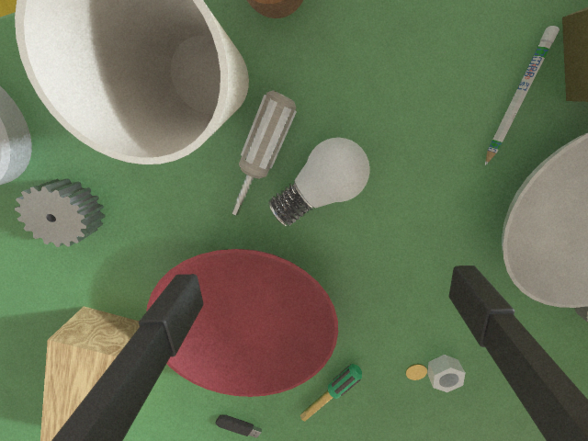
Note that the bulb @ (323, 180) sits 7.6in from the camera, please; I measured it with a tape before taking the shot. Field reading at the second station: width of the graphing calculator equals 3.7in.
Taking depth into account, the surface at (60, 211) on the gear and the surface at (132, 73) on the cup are 5in apart.
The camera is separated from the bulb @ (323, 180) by 7.6in.
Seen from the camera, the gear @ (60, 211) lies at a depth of 9.4in.
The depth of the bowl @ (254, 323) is 11.6in.
